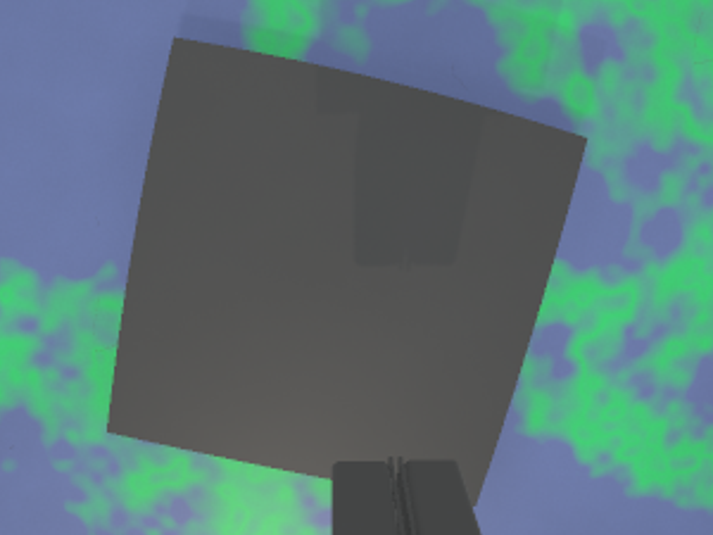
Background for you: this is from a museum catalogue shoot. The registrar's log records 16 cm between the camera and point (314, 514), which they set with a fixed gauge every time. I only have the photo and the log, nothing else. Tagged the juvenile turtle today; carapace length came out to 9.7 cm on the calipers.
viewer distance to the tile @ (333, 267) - 14.3 cm
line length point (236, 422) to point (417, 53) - 8.3 cm
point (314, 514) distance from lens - 16 cm
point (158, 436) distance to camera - 14.8 cm
